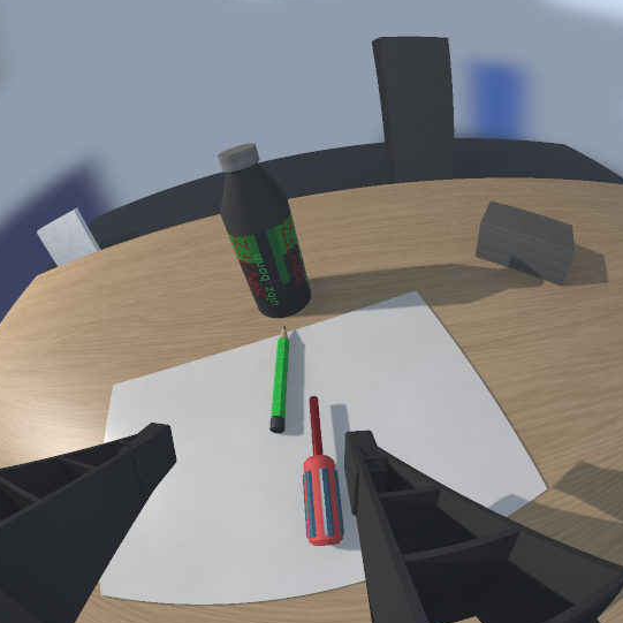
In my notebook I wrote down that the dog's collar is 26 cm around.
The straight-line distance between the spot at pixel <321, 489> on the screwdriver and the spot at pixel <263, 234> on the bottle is 18 cm.
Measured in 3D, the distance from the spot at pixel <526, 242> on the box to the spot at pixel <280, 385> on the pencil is 26.7 cm.
